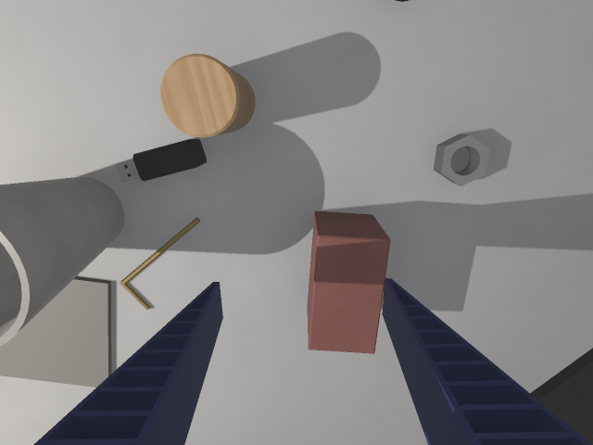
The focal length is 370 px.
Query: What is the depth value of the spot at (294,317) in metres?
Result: 0.257
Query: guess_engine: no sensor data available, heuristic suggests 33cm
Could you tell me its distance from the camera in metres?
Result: 0.257
